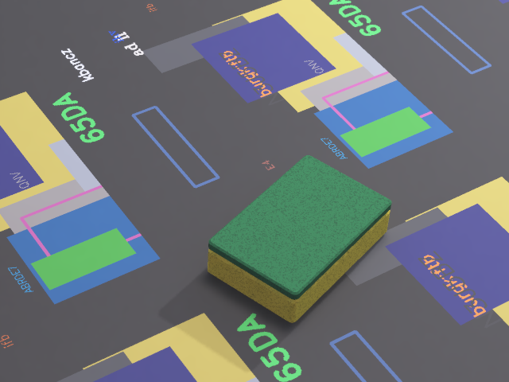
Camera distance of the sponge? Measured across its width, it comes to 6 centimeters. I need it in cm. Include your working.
Real size ≈ 6.0 cm (as stated)
Edge pixels: (259, 195), (340, 277)
Apparent size = √((340 - 259)² + (277 - 195)²) = 115 px
Focal length ≈ 1410 px
Depth = focal length · real size / apparent size = 1410 · 6.0 / 115 = 73.6 cm
